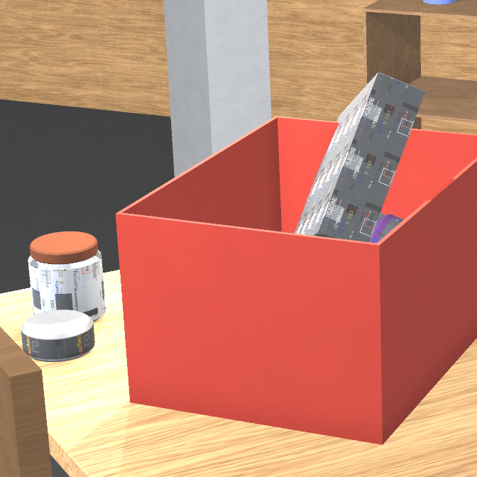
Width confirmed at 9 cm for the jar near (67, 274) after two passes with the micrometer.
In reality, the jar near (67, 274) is 9 cm wide.
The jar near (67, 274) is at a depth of 212 cm.
